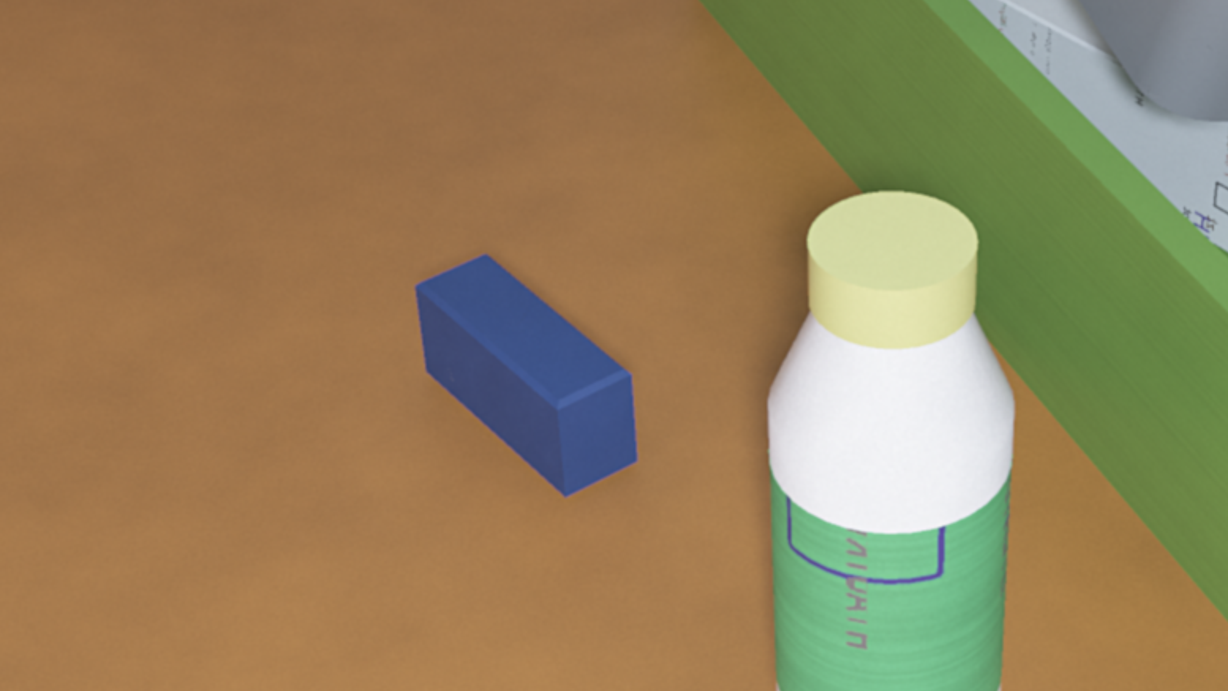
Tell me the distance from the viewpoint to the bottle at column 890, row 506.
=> Around 48.1 centimeters
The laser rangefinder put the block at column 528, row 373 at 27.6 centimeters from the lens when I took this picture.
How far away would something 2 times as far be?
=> 55.2 centimeters
